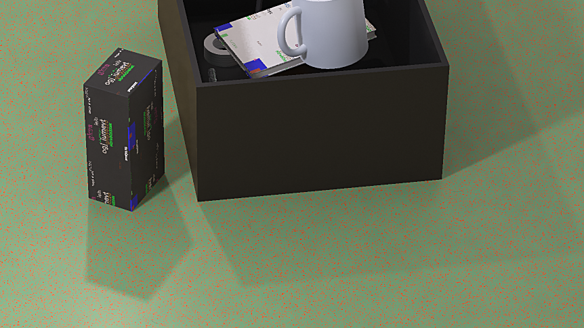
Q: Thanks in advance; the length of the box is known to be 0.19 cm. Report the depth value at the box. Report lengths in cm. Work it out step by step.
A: 0.19 cm can't be right, so I'll go by the picture.
Actual span ≈ 19.3 cm
Endpoints: (122, 48), (125, 209)
Apparent span = sqrt((125 - 122)^2 + (209 - 48)^2) = 161 px
Focal length ≈ 2270 px
Depth = focal length * actual span / apparent span = 2270 * 19.3 / 161 = 272.1 cm
